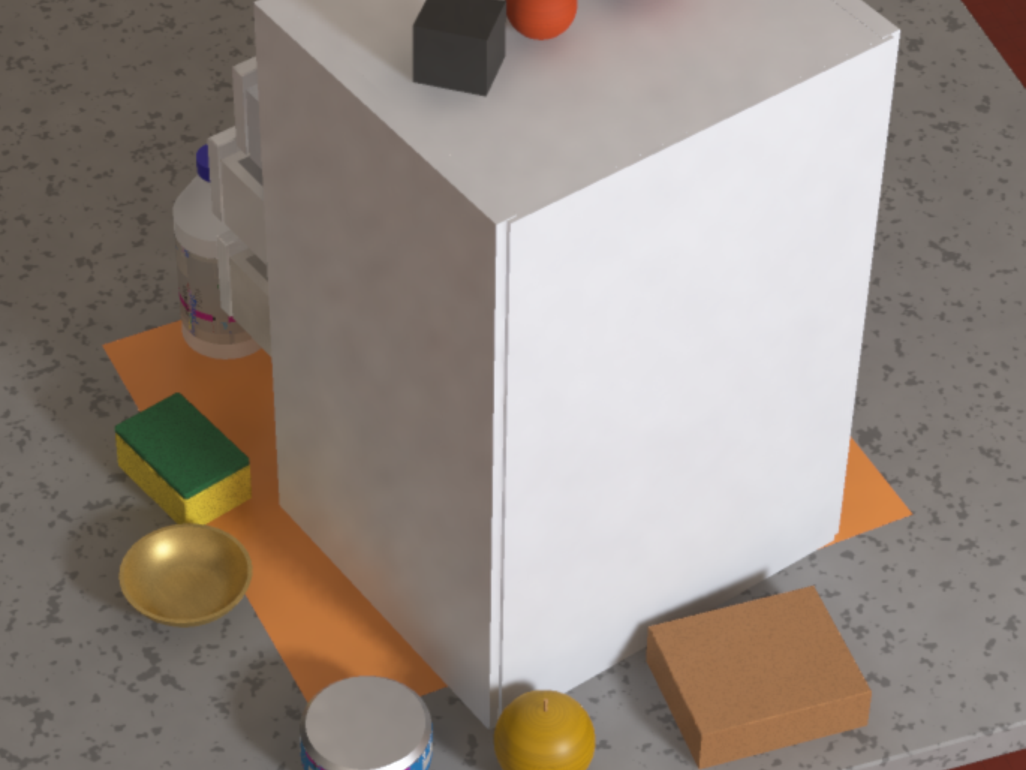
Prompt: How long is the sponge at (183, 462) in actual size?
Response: about 0.1 metres

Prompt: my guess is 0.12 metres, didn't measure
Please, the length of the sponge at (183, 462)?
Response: about 0.1 metres

